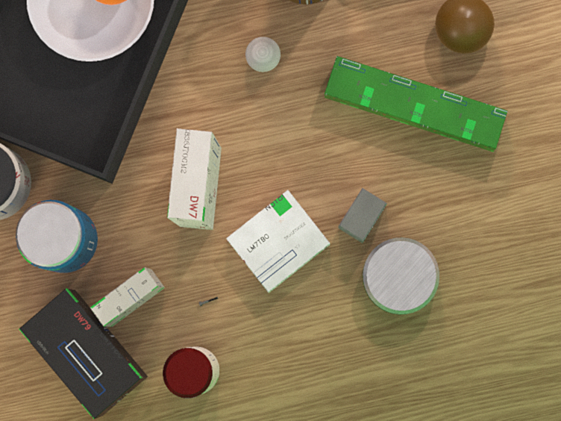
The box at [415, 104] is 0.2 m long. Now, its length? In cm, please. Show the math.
True size ≈ 20.0 cm (from the question)
No estimate is needed, so the answer is 20.0 cm.
